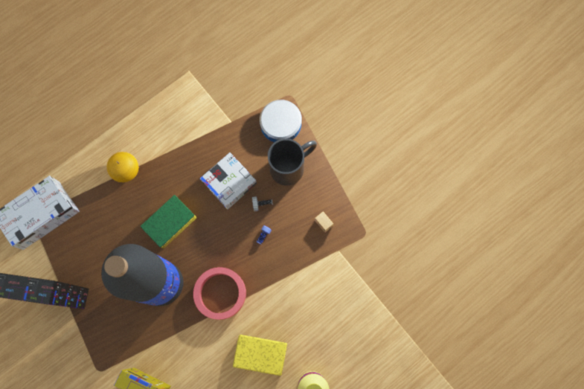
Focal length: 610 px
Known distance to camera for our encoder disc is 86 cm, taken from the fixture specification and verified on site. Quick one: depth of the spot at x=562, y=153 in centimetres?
189.7
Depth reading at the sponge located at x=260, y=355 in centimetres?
114.9
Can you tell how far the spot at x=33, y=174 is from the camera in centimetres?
189.7
